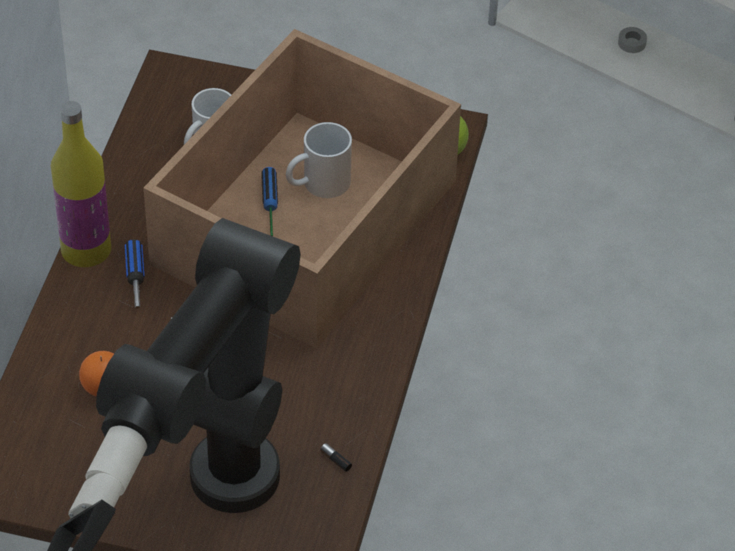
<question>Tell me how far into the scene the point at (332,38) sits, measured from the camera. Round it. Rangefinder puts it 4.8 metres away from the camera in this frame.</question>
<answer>4.8 metres</answer>
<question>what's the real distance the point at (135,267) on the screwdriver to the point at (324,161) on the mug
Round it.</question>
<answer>about 0.3 metres</answer>
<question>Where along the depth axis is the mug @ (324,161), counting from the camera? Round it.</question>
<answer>about 3.5 metres</answer>
